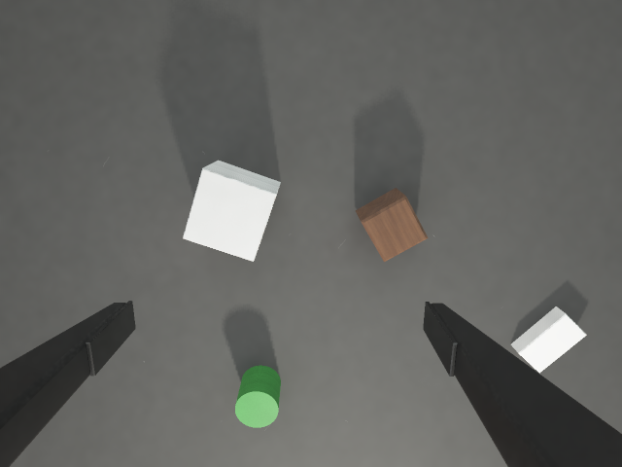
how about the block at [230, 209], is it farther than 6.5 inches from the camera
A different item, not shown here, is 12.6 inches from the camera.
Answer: yes
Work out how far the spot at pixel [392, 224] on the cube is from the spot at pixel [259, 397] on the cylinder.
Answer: approximately 5.7 inches
